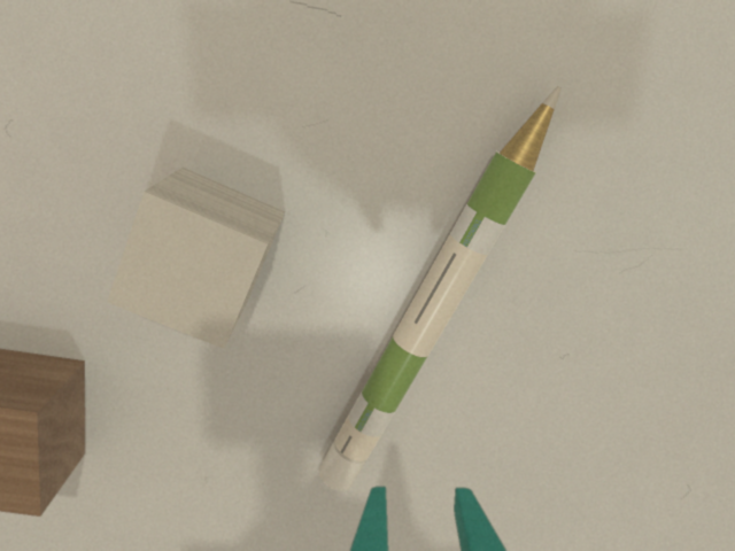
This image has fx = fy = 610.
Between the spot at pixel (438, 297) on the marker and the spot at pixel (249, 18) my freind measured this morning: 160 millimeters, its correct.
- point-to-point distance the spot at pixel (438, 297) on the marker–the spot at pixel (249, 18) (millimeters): 160
